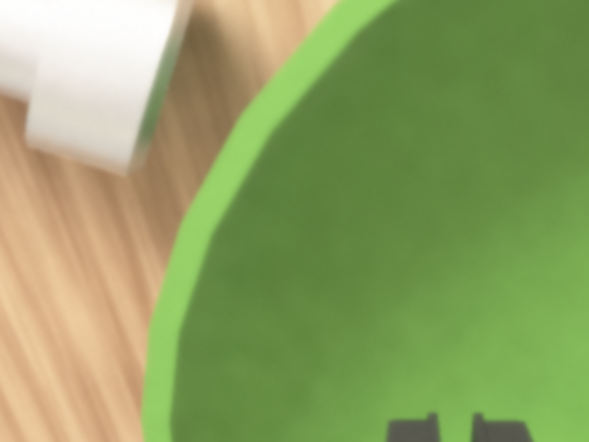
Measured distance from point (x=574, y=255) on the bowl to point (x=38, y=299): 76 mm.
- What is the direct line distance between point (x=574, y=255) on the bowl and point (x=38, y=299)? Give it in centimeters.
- 7.6 cm
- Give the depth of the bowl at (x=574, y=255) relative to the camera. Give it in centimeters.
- 13.7 cm
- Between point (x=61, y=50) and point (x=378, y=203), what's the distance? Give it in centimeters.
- 4.4 cm
